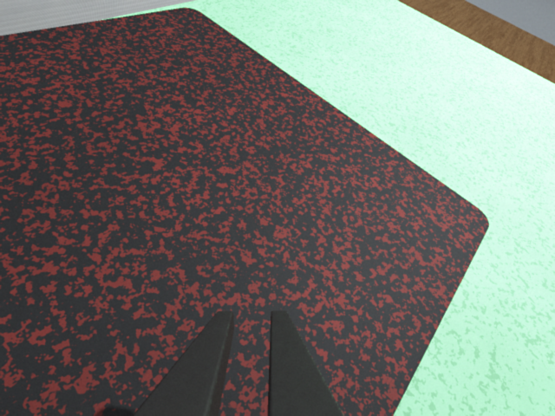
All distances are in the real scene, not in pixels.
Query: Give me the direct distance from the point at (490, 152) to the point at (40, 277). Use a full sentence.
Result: Taking depth into account, the point at (490, 152) and the point at (40, 277) are 379 millimetres apart.
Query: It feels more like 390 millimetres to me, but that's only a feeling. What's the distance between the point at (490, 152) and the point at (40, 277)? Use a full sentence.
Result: The distance from the point at (490, 152) to the point at (40, 277) is 379 millimetres.
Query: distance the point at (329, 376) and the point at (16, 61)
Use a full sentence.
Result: The segment joining the point at (329, 376) and the point at (16, 61) has a length of 295 millimetres.
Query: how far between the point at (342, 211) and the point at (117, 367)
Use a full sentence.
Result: In the real scene, the point at (342, 211) and the point at (117, 367) are separated by 159 millimetres, point to point.
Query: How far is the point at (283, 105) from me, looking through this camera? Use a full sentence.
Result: The point at (283, 105) has a depth from the camera of 297 millimetres.
